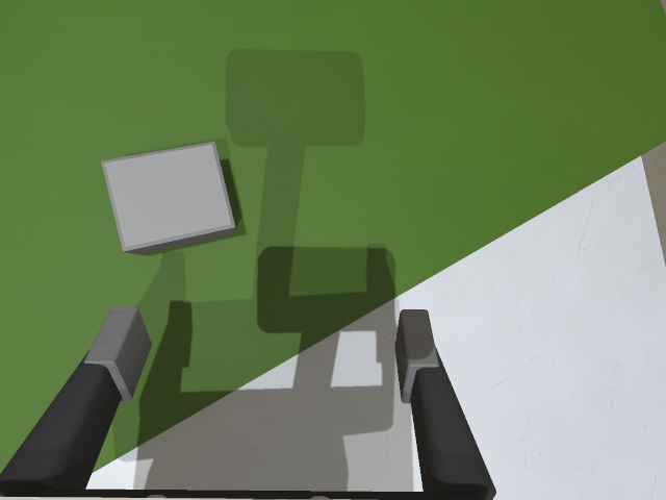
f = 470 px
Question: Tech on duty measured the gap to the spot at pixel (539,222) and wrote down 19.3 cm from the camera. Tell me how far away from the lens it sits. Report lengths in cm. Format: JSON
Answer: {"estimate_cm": 19.3}

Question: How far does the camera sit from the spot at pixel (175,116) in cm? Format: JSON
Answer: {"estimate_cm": 16}

